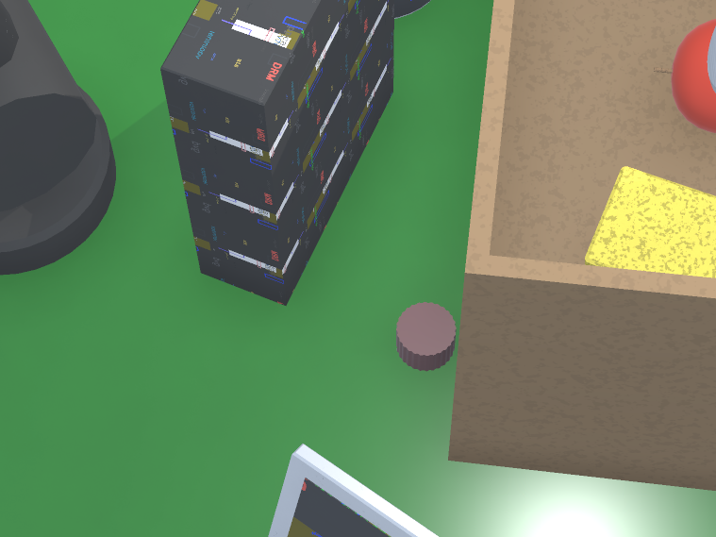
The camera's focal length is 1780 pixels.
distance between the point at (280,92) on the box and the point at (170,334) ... 211 millimetres.
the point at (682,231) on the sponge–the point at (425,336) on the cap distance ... 147 millimetres.
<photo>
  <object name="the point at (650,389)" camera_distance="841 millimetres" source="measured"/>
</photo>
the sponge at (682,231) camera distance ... 933 millimetres.
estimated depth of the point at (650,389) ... 841 millimetres.
